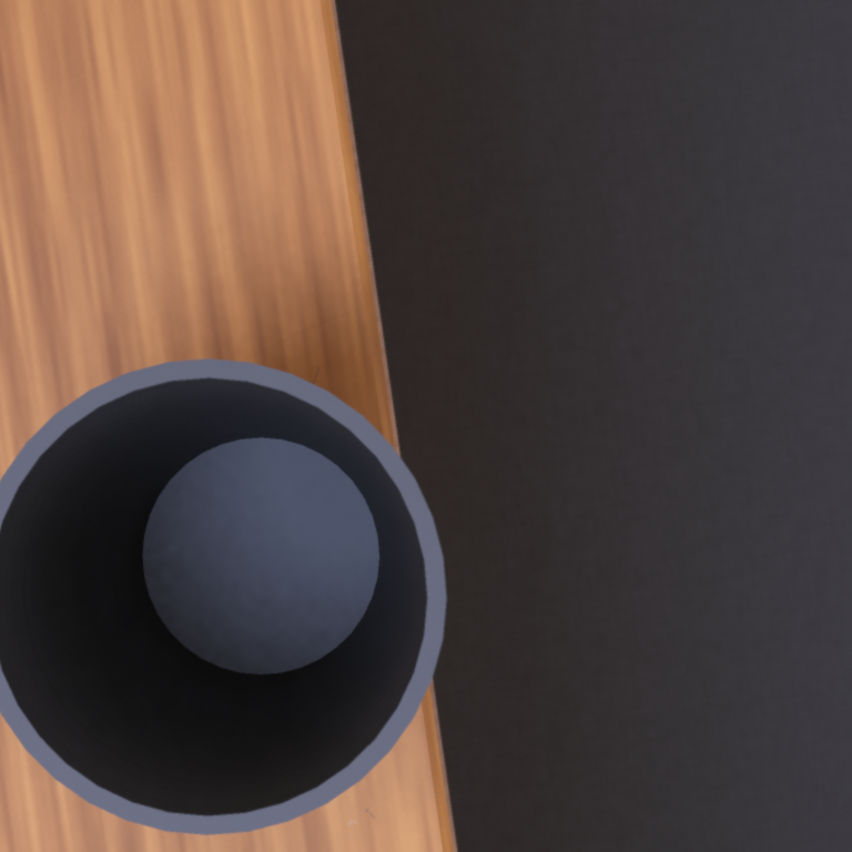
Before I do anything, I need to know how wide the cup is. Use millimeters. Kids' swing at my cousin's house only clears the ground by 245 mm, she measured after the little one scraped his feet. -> roughly 74 mm
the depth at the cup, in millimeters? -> roughly 530 mm
